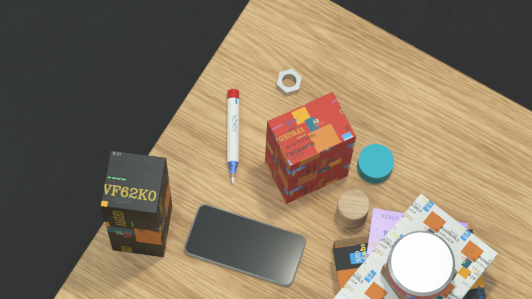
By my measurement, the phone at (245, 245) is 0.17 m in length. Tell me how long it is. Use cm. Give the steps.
Actual span ~ 17.0 cm (your figure)
So the length is 17.0 cm.
